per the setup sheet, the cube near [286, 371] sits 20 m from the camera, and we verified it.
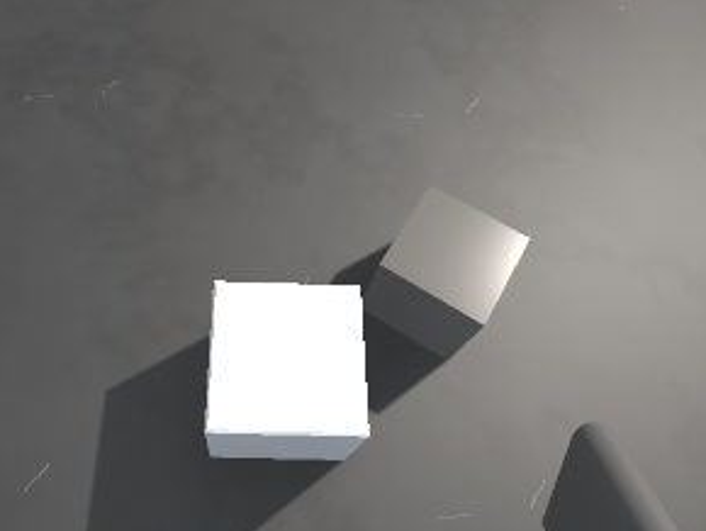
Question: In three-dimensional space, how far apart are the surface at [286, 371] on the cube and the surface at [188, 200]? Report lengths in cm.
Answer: 11.7 centimeters

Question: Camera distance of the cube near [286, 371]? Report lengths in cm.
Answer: Roughly 20 centimeters. The 20 m figure must have the wrong number or unit.

